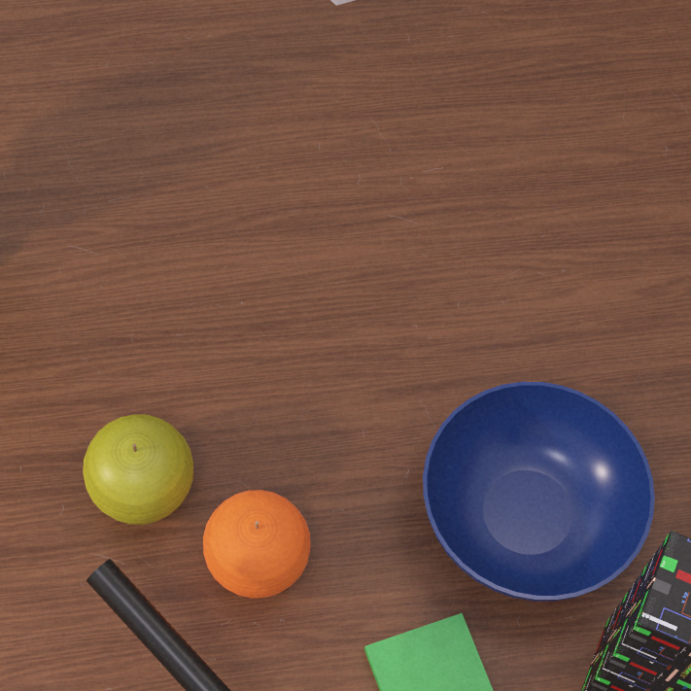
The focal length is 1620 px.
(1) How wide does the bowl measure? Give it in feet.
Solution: around 0.6 feet
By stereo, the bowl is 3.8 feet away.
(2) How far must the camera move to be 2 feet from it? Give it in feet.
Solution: 1.8 feet
